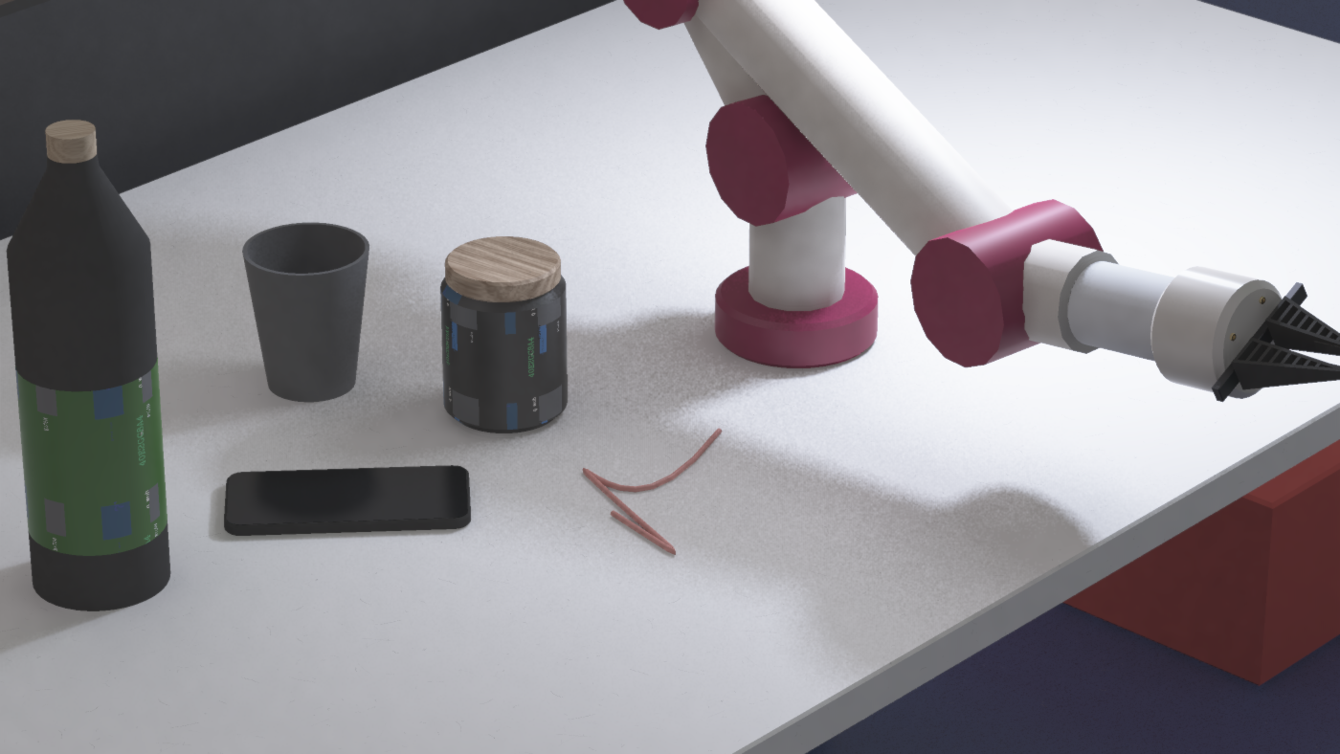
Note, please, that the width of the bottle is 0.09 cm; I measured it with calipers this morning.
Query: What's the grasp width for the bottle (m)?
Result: I think there's been a mix-up: it looks like 0.09 metres, not 0.09 cm.
